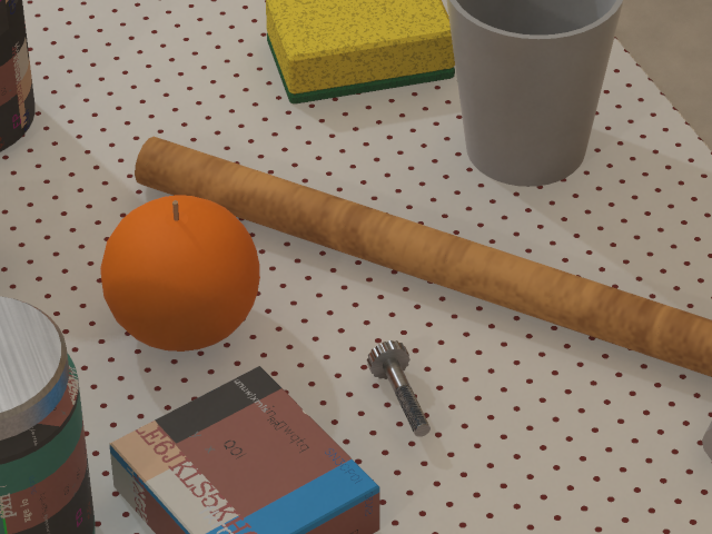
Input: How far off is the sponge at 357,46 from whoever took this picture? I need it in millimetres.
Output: 1266 mm.
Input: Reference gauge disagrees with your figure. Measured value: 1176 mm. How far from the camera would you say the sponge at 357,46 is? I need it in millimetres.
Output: 1176 mm.
